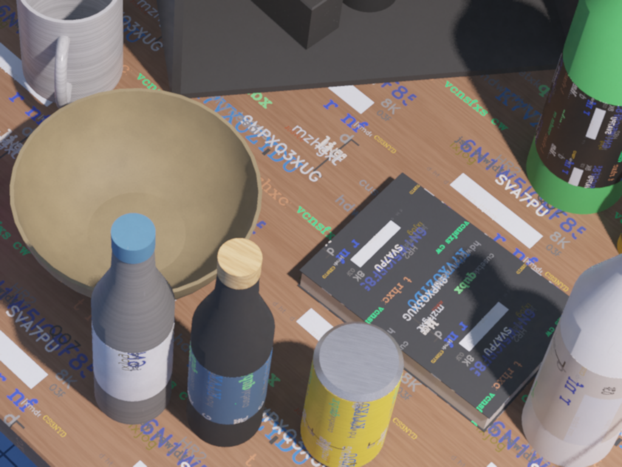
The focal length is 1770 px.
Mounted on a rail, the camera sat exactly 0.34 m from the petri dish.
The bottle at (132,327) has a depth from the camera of 1.25 m.
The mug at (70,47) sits 1.46 m from the camera.
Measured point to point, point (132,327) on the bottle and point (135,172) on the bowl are 0.27 m apart.
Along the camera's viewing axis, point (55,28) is 1.44 m out.
